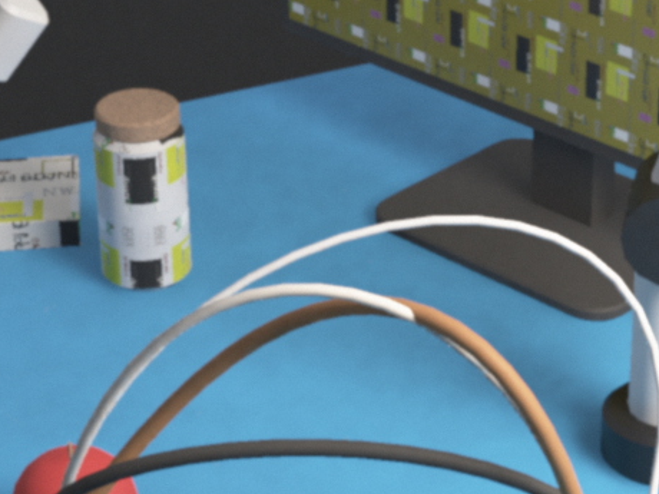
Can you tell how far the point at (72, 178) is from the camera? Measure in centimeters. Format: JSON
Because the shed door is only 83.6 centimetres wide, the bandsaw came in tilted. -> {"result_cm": 172.5}
